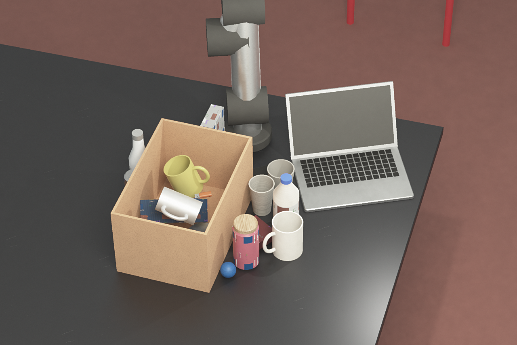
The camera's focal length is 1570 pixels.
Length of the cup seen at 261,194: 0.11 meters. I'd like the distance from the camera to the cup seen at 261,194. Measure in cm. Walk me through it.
Physical size = 11.0 cm (as stated)
Endpoints: (261, 174), (261, 215)
Size in pixels = 215 - 174 = 41 px
Distance from the camera = focal length * physical size / size in pixels = 1570 * 11.0 / 41 = 421.2 cm
